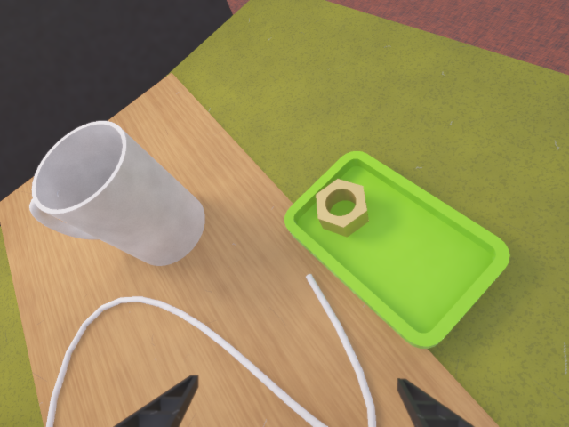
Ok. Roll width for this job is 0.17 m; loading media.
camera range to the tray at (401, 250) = 0.26 m
